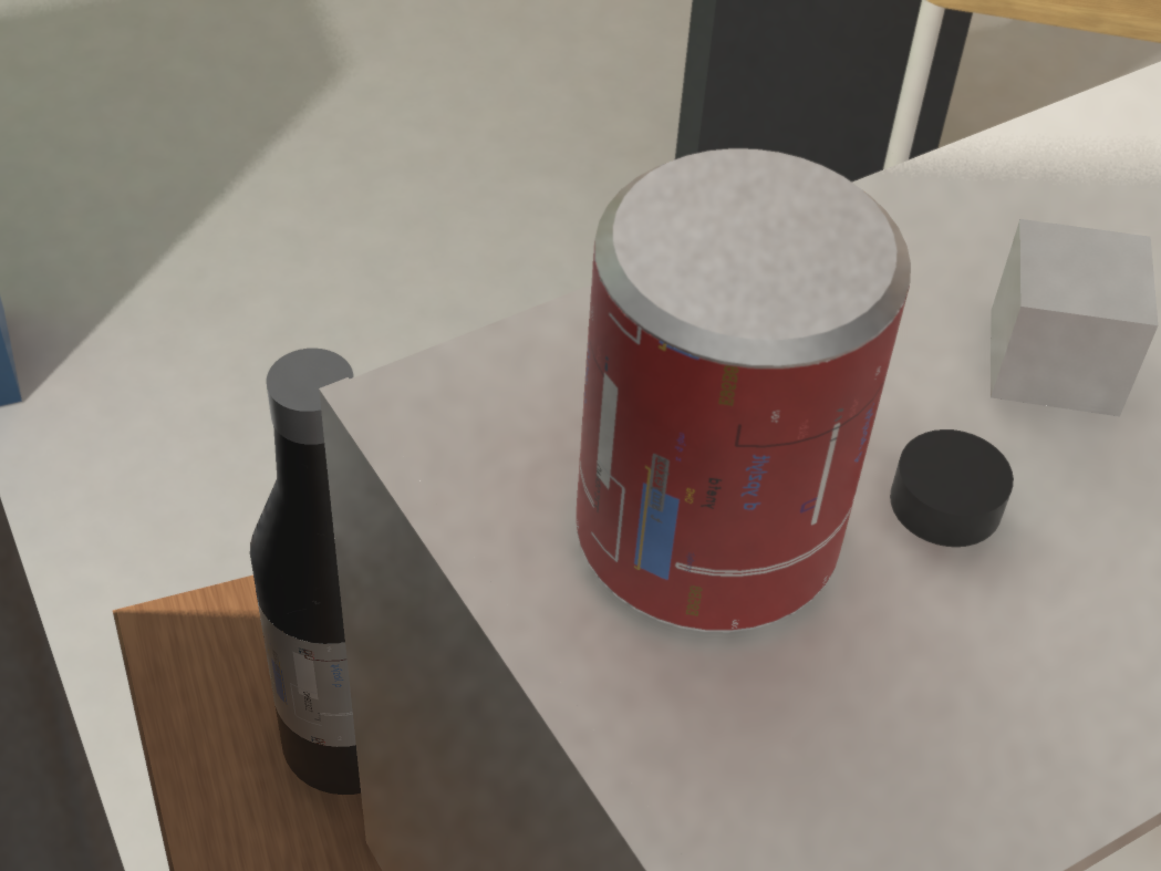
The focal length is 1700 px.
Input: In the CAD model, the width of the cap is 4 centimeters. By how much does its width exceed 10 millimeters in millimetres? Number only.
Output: 30
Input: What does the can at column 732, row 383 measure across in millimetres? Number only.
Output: 93
